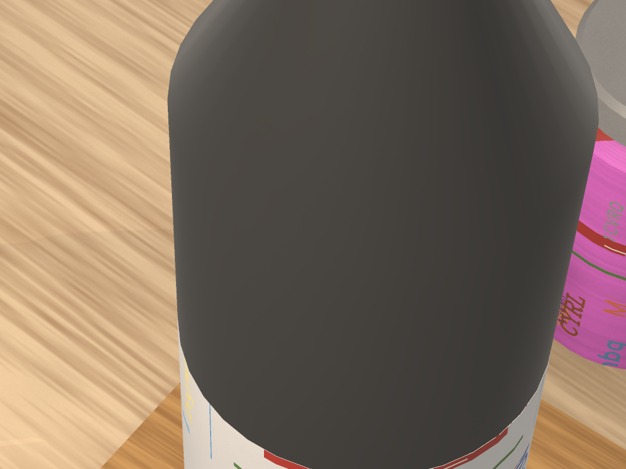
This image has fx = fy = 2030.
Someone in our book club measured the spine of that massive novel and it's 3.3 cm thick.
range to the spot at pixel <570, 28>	74.8 cm
